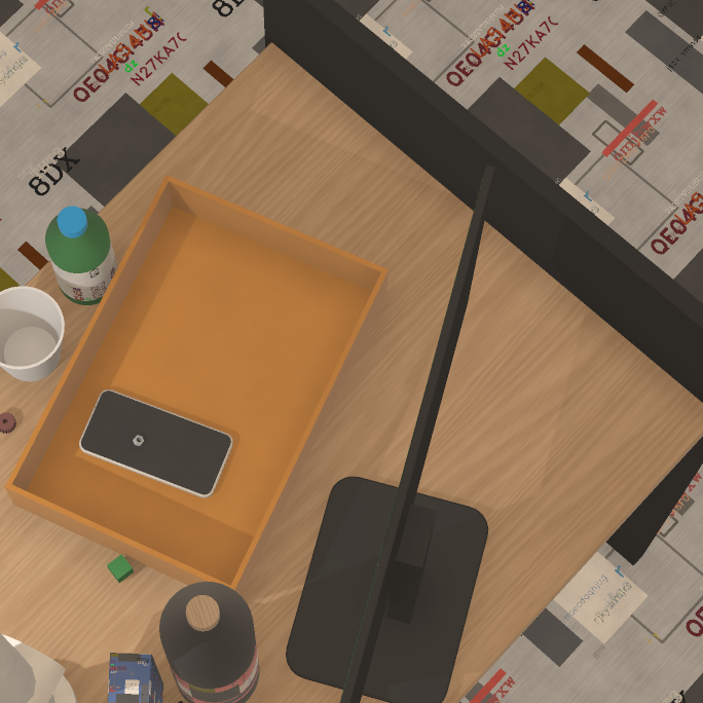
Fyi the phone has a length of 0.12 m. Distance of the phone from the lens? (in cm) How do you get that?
Actual size: about 12.0 cm (from the question)
Edge pixels: (89, 417), (222, 468)
Size in the image = sqrt((222 - 89)^2 + (468 - 417)^2) = 142 px
Focal length: about 2190 px
Distance from the camera = focal length * actual size / size in the image = 2190 * 12.0 / 142 = 185.1 cm
